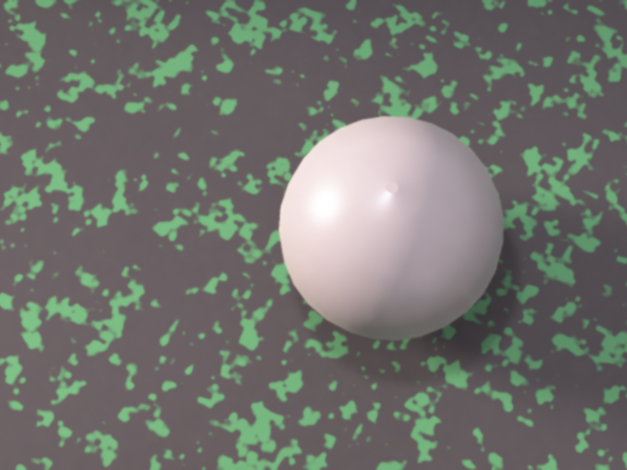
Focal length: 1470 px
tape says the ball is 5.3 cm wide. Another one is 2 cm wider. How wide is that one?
It works out to 7.3 cm.
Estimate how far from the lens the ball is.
Depth: 33.5 cm.
